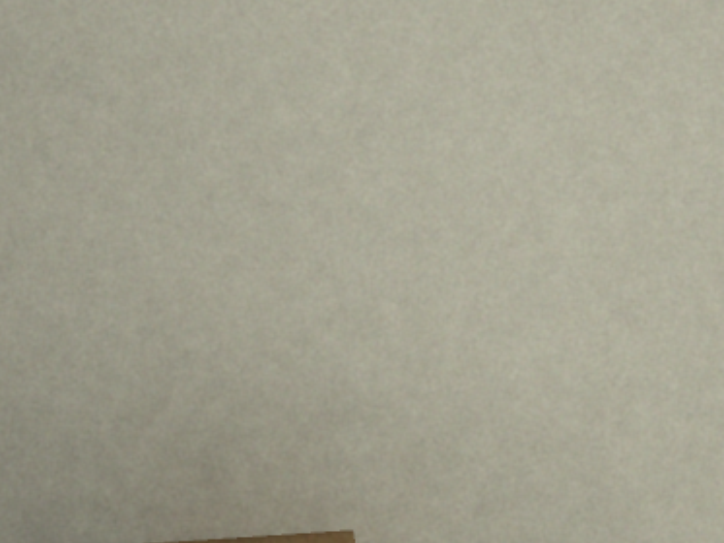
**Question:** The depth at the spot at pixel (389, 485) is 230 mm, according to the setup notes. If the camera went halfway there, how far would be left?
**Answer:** Going by the figure you gave, it's 115 mm.

